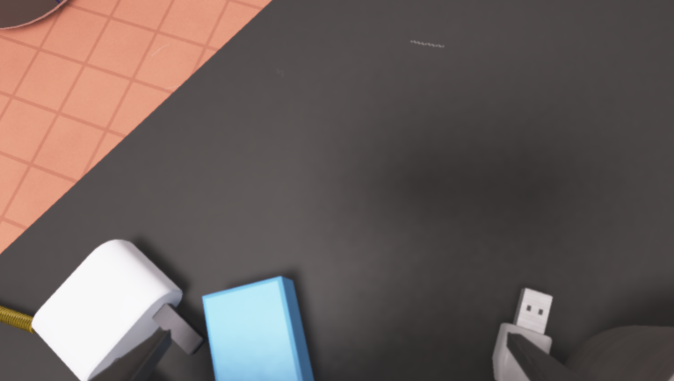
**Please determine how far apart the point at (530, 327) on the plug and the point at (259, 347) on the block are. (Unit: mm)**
80

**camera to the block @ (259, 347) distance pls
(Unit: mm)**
134

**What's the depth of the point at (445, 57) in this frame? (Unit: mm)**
174

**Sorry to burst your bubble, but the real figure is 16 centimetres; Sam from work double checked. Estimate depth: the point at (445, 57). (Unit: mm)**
160

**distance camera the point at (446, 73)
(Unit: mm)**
158

